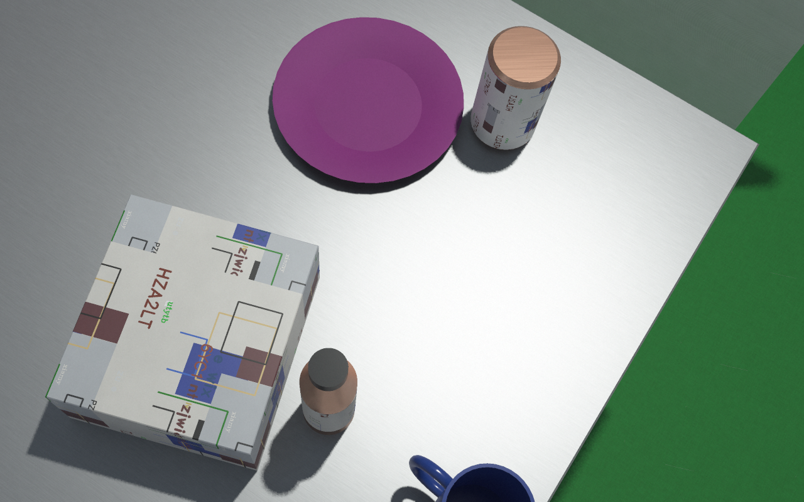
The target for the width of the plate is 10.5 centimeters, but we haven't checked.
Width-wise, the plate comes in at 18.8 centimeters.
